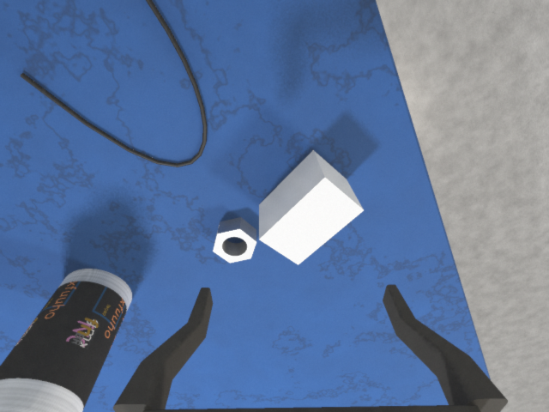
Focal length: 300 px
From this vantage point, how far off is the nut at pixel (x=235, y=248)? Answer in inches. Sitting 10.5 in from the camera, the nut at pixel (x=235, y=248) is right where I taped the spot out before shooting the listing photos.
10.5 in
